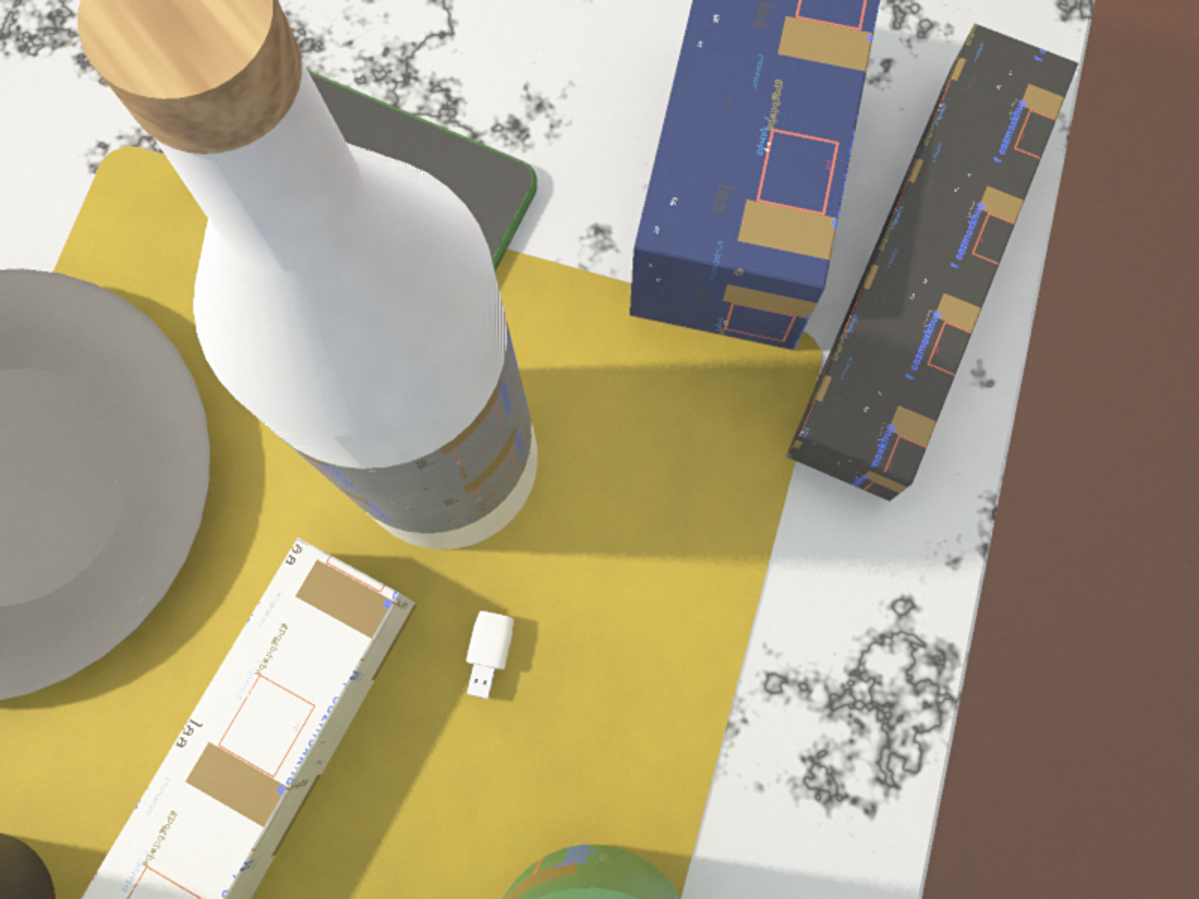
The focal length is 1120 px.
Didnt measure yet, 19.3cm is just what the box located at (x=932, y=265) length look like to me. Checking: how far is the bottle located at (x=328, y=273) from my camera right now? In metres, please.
~0.234 metres
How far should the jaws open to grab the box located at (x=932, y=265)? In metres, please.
~0.047 metres
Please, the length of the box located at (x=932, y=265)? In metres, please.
~0.199 metres
